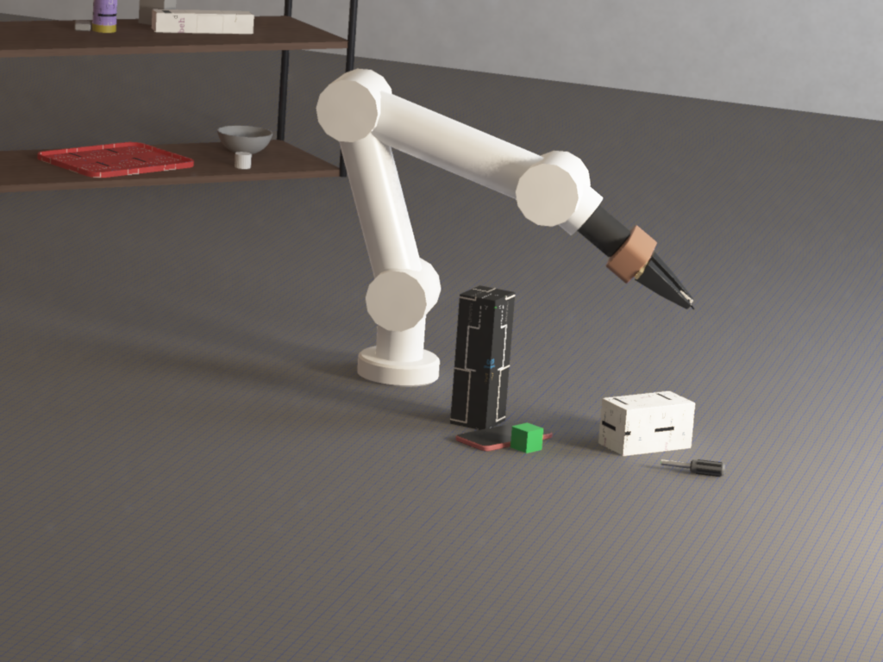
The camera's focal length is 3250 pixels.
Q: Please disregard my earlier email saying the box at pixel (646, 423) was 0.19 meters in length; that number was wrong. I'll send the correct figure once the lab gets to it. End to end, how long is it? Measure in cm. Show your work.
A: Depth ≈ 500.0 cm
Opposite edges: (599, 428), (692, 418)
Apparent span = √((692 - 599)² + (428 - 418)²) = 94 px
Actual span = depth × apparent span / focal length = 500.0 × 94 / 3250 = 14.5 cm
